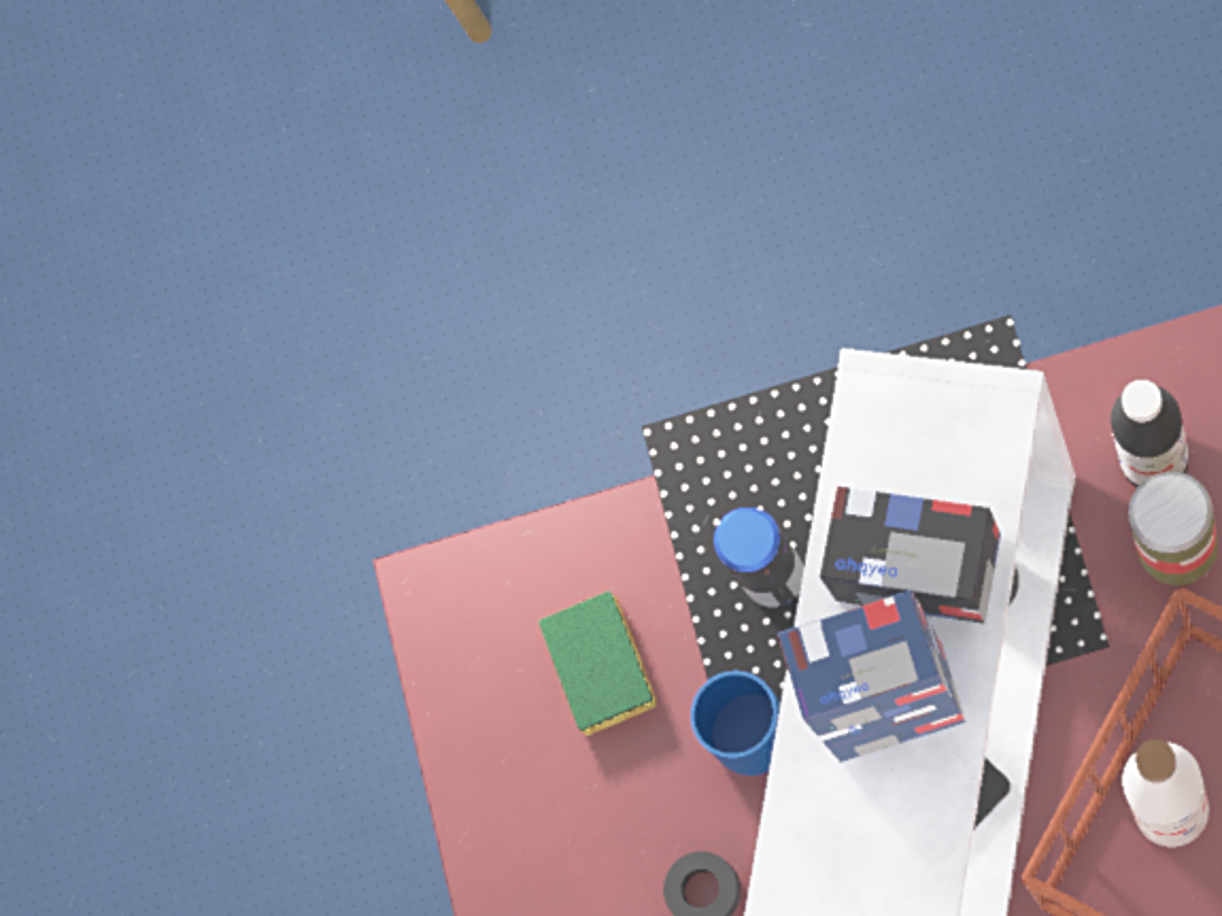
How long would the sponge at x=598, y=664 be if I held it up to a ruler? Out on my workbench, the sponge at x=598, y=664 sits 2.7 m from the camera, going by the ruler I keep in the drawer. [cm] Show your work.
Distance from the camera = 270.0 cm (your figure)
Edges: (575, 605), (619, 720)
Span in pixels = sqrt((619 - 575)**2 + (720 - 605)**2) = 123 px
Focal length ~ 3210 px
Physical span = distance from the camera * span in pixels / focal length = 270.0 * 123 / 3210 = 10.3 cm
